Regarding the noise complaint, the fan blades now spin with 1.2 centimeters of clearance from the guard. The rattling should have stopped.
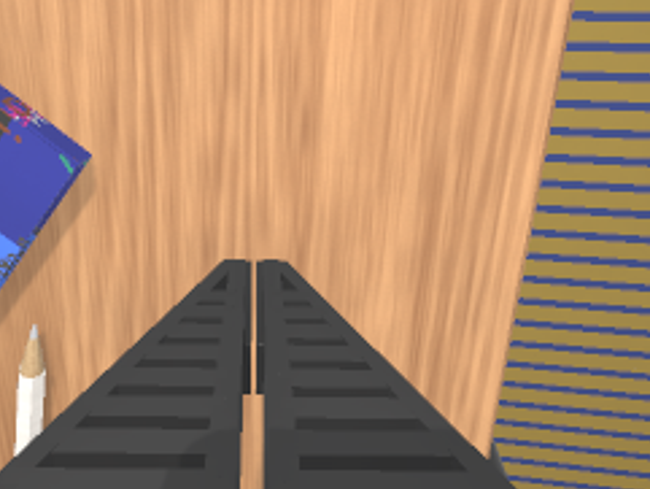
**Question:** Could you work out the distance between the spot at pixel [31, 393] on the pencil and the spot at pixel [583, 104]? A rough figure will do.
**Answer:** 104 centimeters

